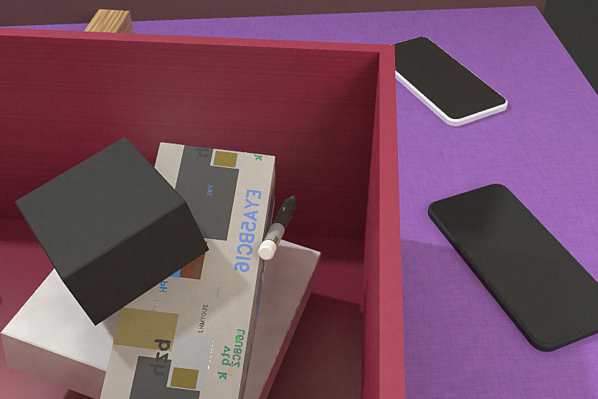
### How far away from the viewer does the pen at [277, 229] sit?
approx. 0.405 m

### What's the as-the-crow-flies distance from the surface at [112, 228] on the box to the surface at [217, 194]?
approx. 0.067 m

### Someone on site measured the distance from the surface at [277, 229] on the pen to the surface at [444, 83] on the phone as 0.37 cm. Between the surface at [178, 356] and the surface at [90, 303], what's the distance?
approx. 0.051 m

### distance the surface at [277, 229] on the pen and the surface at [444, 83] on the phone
I think there's been a mix-up: it looks like 0.37 m, not 0.37 cm.

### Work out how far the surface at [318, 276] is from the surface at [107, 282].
approx. 0.205 m

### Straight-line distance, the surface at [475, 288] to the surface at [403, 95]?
approx. 0.252 m

